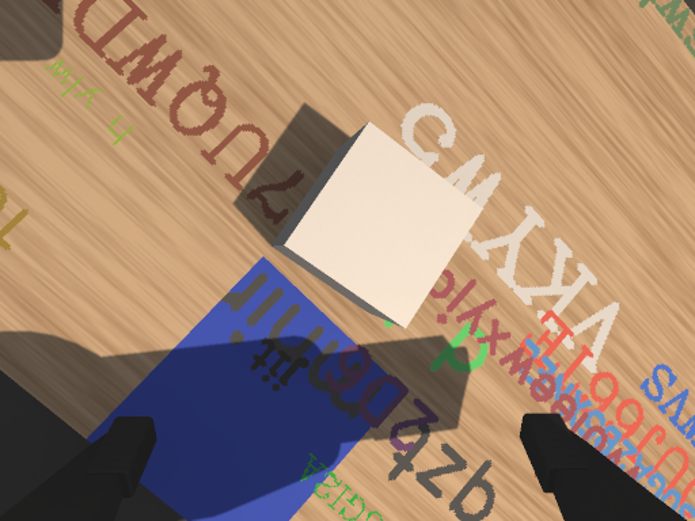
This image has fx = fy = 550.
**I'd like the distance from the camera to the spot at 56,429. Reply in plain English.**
The spot at 56,429 sits about 133 millimetres away.

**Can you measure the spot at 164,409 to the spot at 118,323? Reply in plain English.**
It comes to 24 millimetres.

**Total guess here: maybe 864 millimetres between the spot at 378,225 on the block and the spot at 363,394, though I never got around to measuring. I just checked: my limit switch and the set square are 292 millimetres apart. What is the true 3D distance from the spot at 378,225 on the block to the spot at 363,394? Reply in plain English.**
Somewhere around 55 millimetres.

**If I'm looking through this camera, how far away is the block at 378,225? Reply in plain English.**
About 116 millimetres from the camera.

